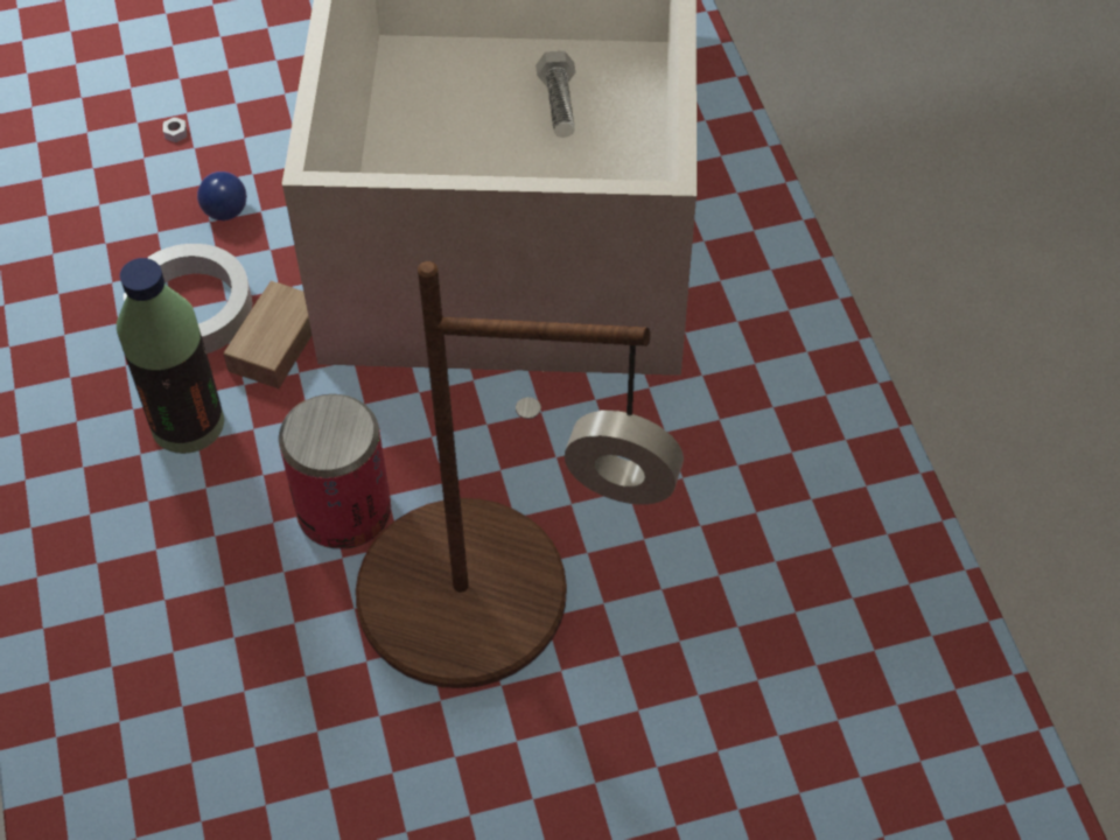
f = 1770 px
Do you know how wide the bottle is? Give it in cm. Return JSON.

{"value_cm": 5.9}

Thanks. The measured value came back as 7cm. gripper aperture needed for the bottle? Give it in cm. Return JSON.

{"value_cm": 7}

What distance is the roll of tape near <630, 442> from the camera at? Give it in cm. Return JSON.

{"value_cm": 126.4}

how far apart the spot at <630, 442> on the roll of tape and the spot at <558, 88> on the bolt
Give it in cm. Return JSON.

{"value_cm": 75.1}

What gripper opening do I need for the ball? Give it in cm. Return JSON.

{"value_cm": 5}

